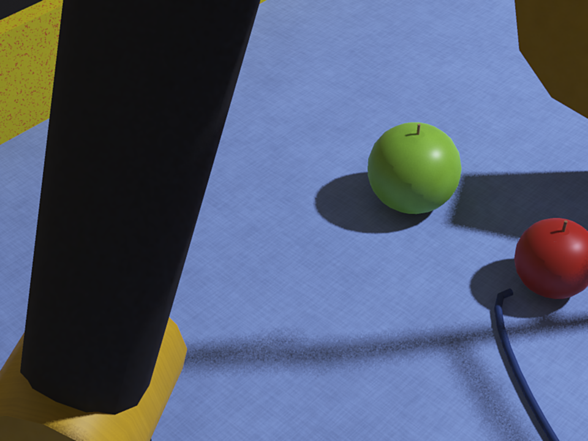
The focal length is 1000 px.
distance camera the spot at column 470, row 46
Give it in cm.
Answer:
107 centimeters
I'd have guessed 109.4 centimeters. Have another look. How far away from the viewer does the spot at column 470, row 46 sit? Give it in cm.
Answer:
107 centimeters
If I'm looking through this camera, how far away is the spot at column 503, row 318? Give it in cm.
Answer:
78.1 centimeters
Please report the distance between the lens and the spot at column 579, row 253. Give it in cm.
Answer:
76.3 centimeters
